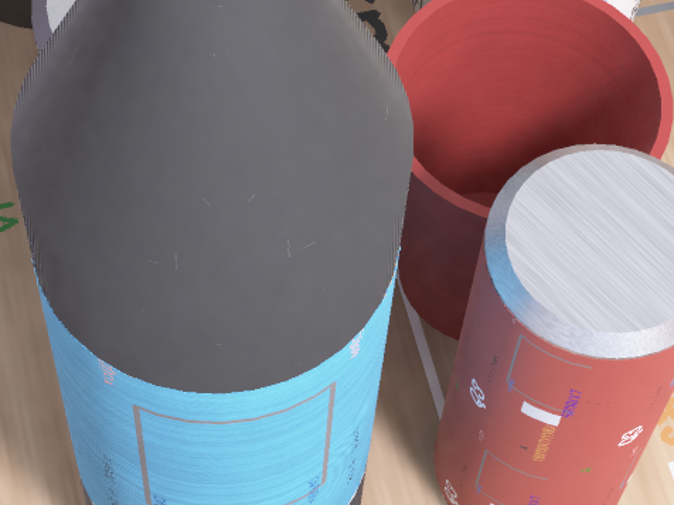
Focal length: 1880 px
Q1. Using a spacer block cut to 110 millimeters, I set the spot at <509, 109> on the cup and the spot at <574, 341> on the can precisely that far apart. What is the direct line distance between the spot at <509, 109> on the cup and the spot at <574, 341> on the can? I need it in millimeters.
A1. 110 millimeters.

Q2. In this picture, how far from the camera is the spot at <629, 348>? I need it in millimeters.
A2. Approximately 303 millimeters.

